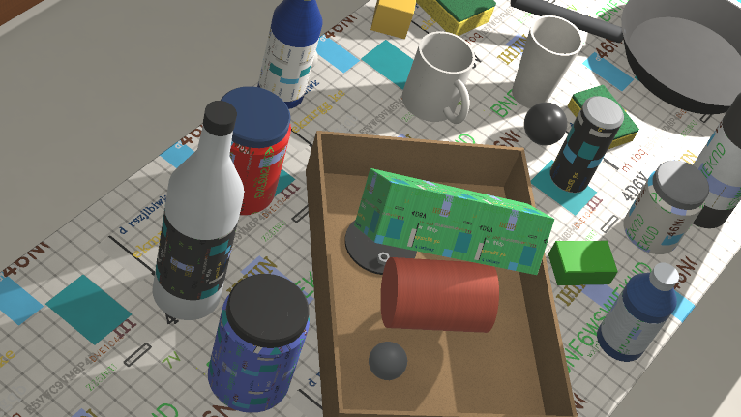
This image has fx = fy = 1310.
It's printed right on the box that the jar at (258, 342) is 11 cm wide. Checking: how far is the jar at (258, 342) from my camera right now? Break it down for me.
True size ≈ 11.0 cm, as given
Endpoints: (217, 332), (300, 353)
Size in the image = √((300 - 217)² + (353 - 332)²) = 86 px
Depth = focal length · true size / size in the image = 1310 · 11.0 / 86 = 167.6 cm
